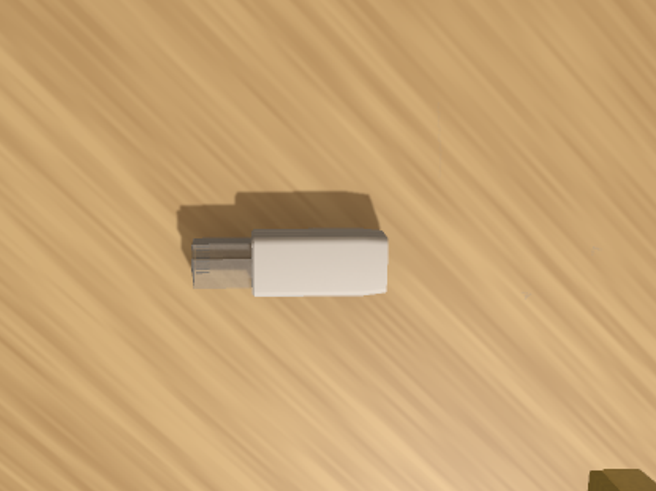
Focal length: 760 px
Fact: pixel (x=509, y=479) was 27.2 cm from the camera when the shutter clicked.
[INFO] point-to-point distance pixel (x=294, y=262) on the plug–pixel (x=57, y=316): 8.1 cm
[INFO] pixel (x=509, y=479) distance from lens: 27.2 cm
